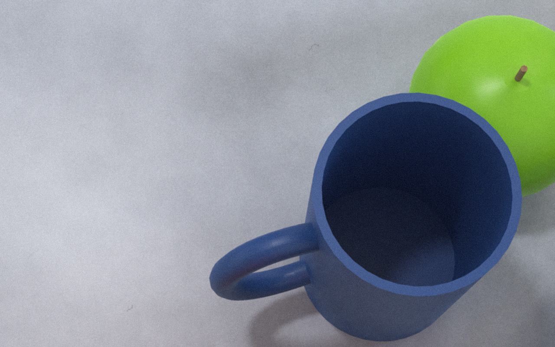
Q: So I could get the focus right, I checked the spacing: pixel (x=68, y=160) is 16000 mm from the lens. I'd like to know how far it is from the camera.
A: About 470 mm, going by the photo. Is 16000 mm a typo?
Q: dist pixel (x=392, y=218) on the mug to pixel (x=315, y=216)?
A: roughly 116 mm
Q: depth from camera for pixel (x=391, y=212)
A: roughly 462 mm
